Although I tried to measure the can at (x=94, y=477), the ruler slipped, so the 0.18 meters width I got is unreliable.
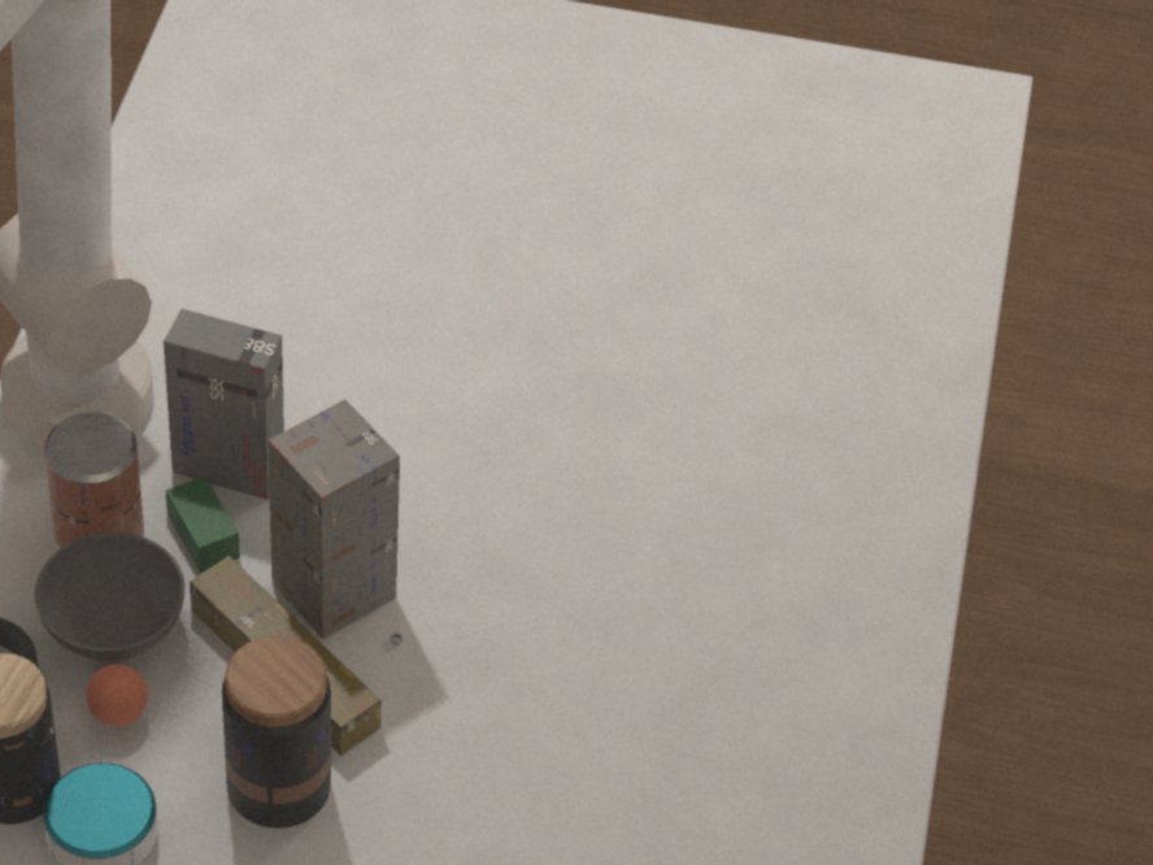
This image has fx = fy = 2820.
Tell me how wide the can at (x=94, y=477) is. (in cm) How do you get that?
Depth ~ 222.9 cm
Opposite edges: (49, 483), (139, 472)
Apparent size = sqrt((139 - 49)**2 + (483 - 472)**2) = 91 px
Real size = depth * apparent size / focal length = 222.9 * 91 / 2820 = 7.2 cm
